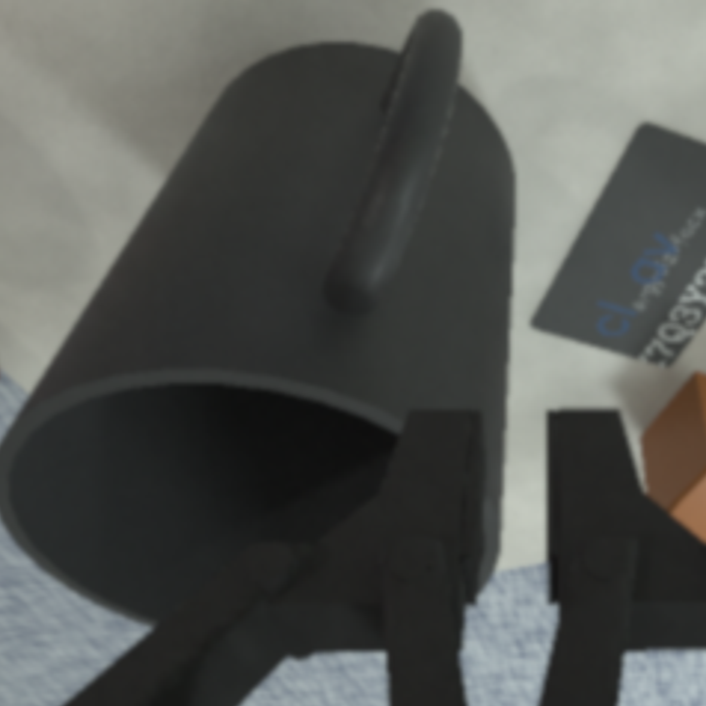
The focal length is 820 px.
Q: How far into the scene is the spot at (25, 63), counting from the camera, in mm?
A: 234 mm.
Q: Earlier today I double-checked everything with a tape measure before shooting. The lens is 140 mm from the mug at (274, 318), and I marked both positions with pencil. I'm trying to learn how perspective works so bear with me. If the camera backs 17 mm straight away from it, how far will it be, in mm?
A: 157 mm.
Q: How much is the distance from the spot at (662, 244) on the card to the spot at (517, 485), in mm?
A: 134 mm.
